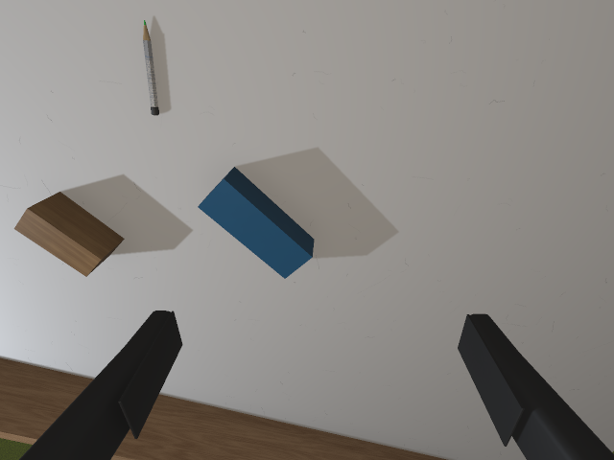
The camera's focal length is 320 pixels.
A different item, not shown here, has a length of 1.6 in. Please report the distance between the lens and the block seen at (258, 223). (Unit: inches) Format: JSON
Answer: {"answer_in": 15}
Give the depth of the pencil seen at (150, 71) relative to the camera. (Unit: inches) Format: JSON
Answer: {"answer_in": 13.5}
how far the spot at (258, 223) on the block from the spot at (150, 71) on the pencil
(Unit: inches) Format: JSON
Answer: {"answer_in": 7.7}
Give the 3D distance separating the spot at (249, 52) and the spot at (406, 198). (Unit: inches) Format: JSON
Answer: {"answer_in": 9.5}
